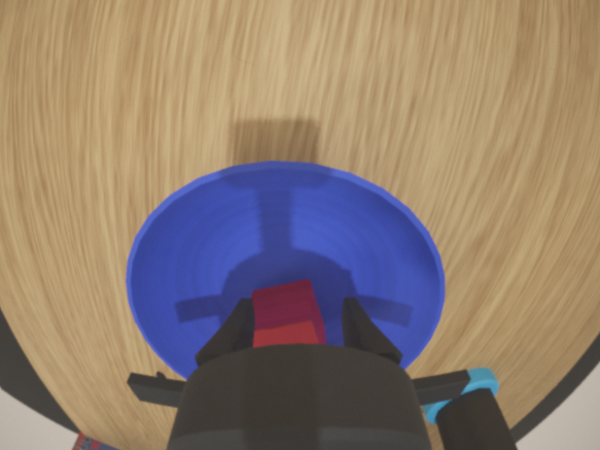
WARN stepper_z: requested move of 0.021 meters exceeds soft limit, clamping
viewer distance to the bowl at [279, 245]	0.168 meters
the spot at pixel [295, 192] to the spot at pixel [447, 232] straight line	0.104 meters
